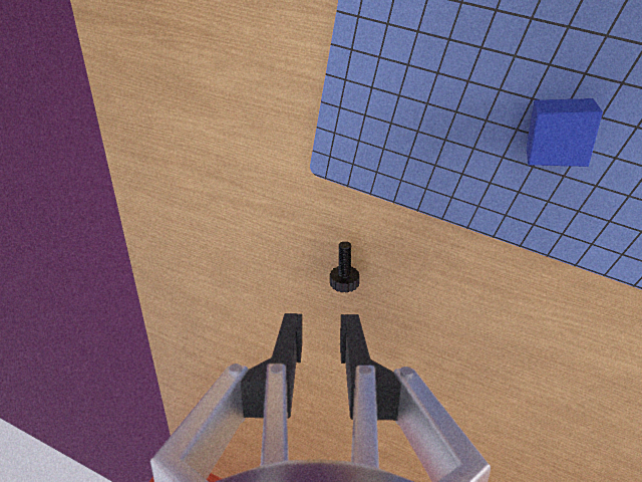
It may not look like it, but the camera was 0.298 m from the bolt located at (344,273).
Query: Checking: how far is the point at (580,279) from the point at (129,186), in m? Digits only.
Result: 0.368
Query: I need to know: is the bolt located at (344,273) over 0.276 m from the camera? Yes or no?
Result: Yes.
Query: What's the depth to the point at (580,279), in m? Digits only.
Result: 0.25
